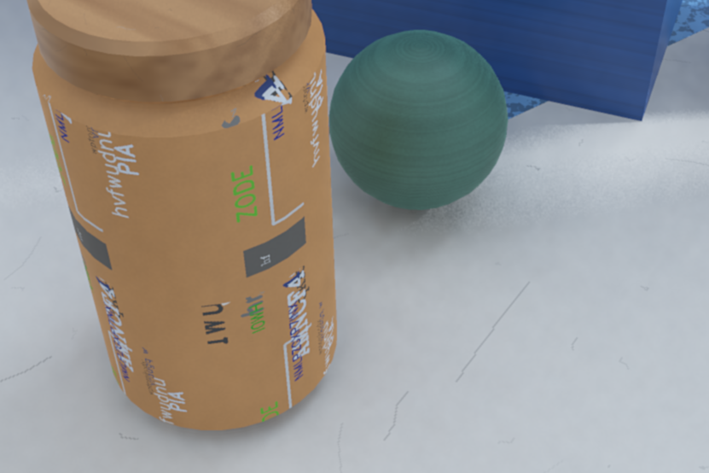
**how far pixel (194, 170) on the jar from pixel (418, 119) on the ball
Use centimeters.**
10.7 cm.

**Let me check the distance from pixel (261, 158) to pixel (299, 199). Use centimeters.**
2 cm.

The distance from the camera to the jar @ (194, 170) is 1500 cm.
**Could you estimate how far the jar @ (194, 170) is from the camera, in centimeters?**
It looks closer to 22.7 cm, so I'd double-check that 1500 cm.

